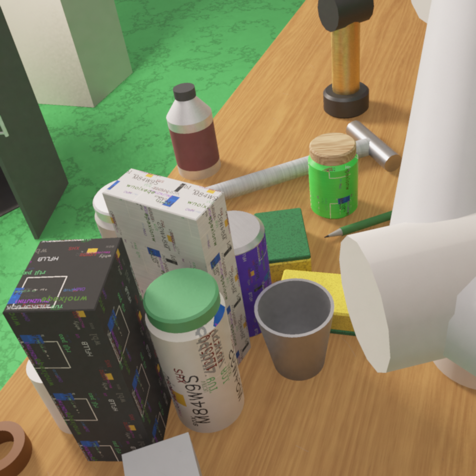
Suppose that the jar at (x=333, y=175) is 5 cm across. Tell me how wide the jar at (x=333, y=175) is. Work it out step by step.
Real size ≈ 5.0 cm, as given
Answer: 5.0 cm
